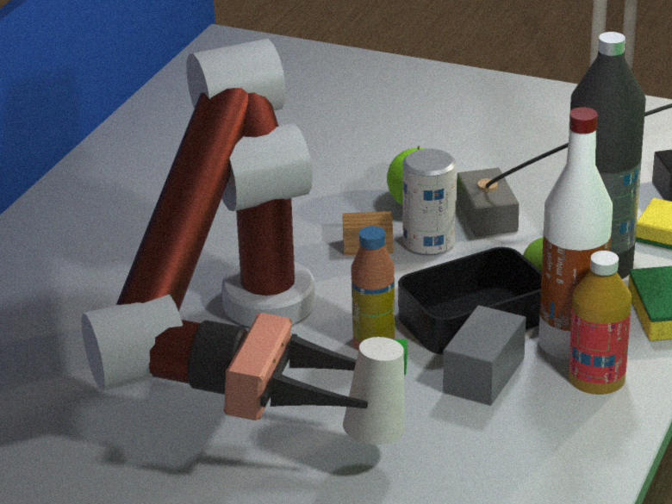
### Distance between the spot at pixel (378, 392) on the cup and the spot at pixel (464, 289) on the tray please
about 0.38 metres

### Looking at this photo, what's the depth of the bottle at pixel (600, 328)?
about 2.03 metres

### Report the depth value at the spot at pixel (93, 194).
about 2.49 metres

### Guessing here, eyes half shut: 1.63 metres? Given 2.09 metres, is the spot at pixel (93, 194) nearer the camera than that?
no

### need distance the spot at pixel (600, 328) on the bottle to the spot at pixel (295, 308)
about 0.38 metres

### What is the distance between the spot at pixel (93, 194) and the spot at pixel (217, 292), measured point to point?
about 0.31 metres

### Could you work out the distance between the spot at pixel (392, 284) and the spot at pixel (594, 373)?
about 0.25 metres

